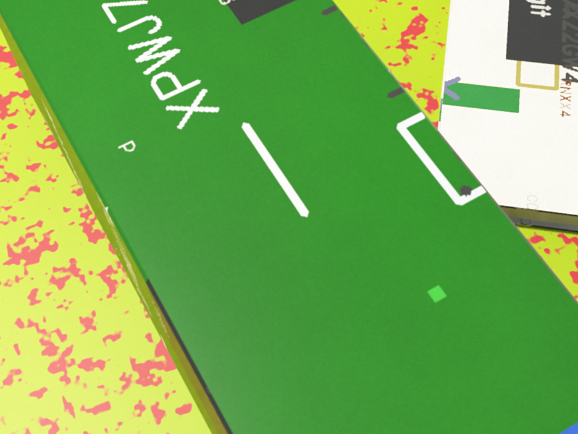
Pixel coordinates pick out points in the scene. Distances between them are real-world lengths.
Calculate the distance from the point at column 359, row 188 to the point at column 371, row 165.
0.6 centimeters
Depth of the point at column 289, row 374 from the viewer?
15.7 centimeters
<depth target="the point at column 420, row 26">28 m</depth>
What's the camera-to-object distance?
I think there's been a mix-up: it looks like 28.3 centimeters, not 28 m.
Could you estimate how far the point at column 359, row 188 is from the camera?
17.6 centimeters
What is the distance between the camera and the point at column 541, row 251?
24.2 centimeters
